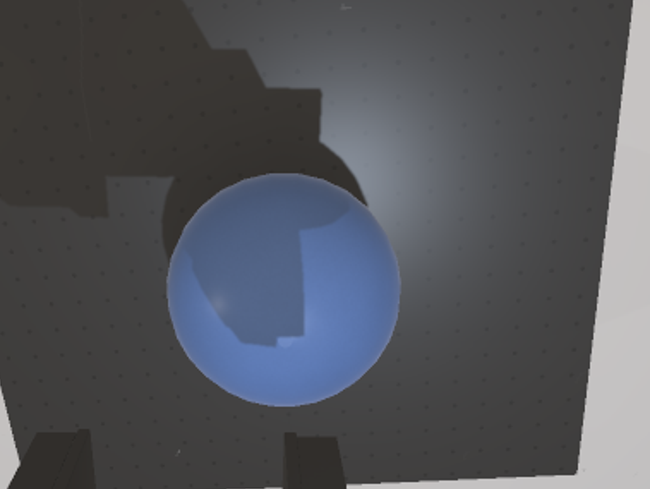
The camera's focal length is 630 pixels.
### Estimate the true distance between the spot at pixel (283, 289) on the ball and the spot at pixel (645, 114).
Approximately 13 centimetres

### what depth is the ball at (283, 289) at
Approximately 15 centimetres

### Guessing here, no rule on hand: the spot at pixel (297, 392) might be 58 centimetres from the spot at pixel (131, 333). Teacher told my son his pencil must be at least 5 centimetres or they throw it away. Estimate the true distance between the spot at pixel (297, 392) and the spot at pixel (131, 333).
Approximately 9 centimetres

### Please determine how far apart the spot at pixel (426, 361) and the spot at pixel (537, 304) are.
Approximately 4 centimetres

